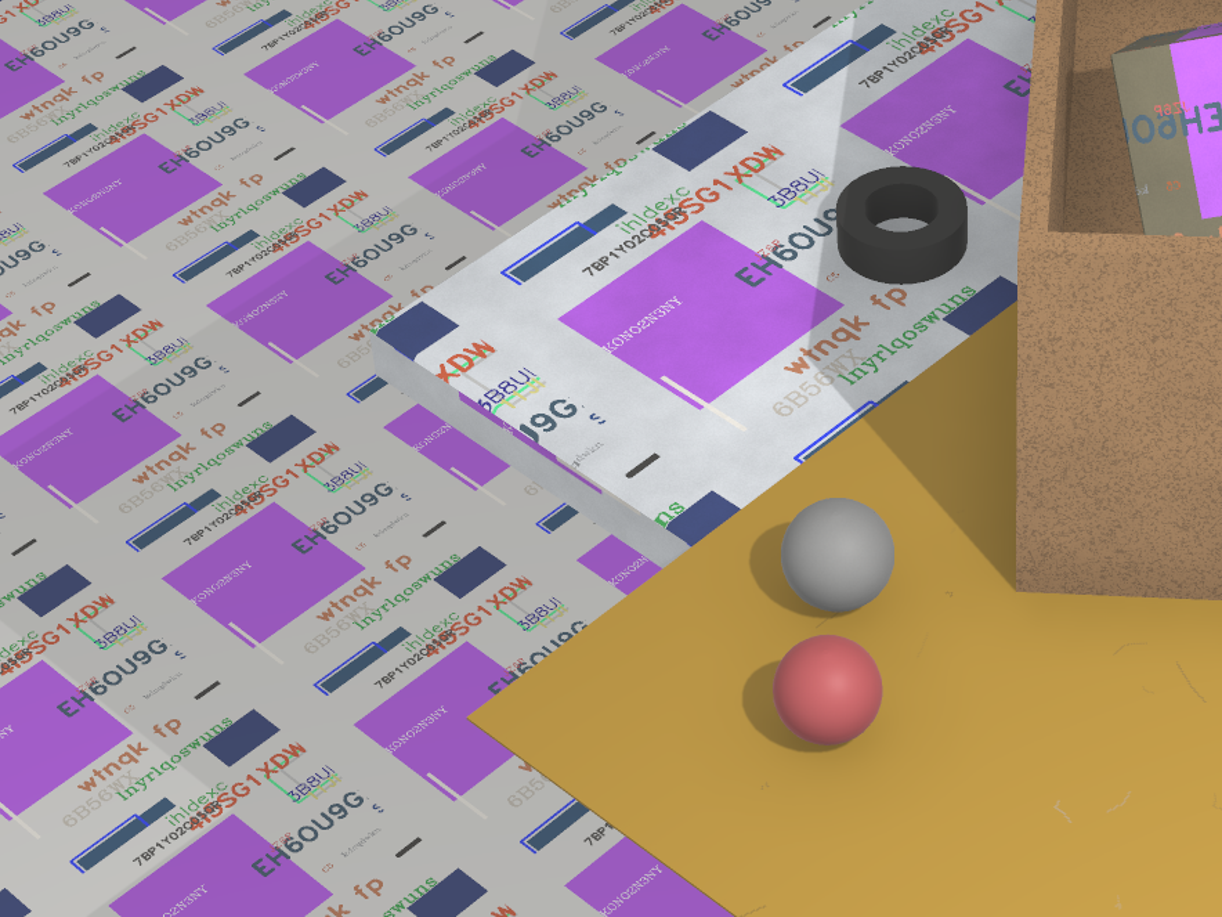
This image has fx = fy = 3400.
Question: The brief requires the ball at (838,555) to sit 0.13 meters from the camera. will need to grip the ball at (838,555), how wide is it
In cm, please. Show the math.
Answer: Distance from the camera ≈ 126.3 cm
Edge pixels: (781, 555), (893, 555)
Span in pixels = 893 - 781 = 112 px
Physical span = distance from the camera · span in pixels / focal length = 126.3 · 112 / 3400 = 4.2 cm
